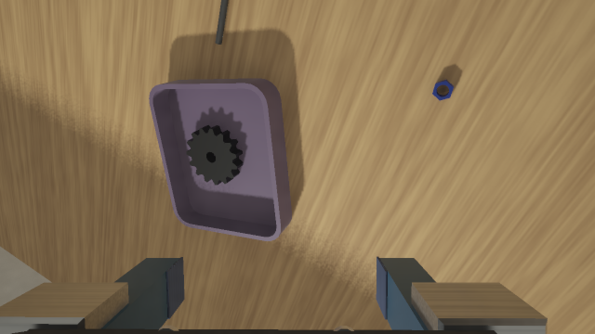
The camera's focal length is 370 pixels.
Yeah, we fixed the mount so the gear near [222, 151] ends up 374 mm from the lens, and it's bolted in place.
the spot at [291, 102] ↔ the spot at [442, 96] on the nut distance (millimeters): 130
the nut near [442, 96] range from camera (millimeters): 281
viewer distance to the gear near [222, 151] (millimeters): 374
